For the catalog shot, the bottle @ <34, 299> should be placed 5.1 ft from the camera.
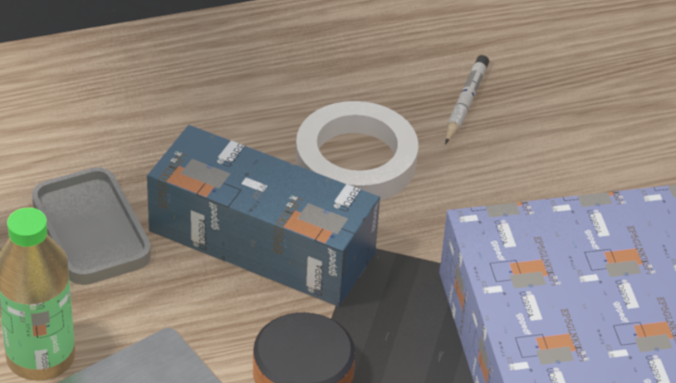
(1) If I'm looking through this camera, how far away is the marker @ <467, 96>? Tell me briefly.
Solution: 6 ft or so.
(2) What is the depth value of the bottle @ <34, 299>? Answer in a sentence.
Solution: I'd say 5 ft.
